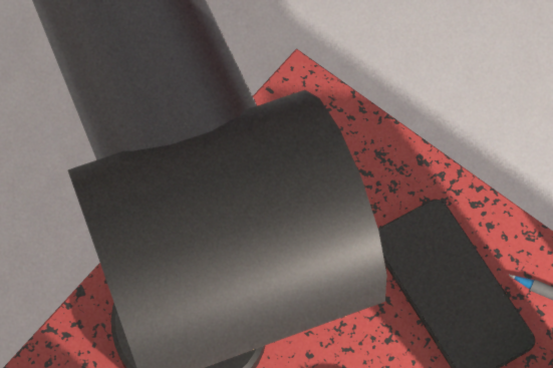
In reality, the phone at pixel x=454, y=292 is 7.5cm wide.
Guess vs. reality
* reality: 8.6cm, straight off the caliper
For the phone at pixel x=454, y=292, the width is 8.6cm.
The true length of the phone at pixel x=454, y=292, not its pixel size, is 17.7cm.
